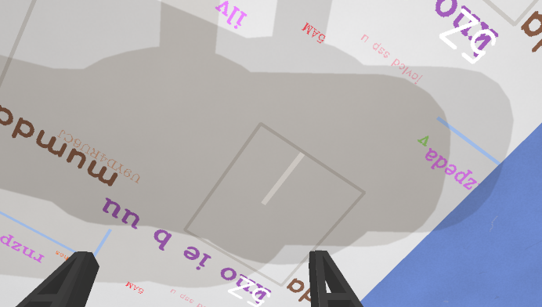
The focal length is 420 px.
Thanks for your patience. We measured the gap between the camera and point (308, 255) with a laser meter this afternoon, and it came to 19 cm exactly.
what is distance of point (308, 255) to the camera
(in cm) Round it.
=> 19 cm
